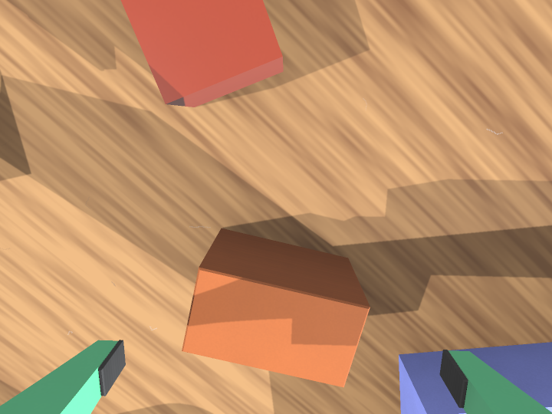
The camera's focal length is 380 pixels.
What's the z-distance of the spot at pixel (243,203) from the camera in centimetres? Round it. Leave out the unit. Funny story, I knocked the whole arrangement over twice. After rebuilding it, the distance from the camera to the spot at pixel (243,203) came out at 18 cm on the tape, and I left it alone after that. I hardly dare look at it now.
18
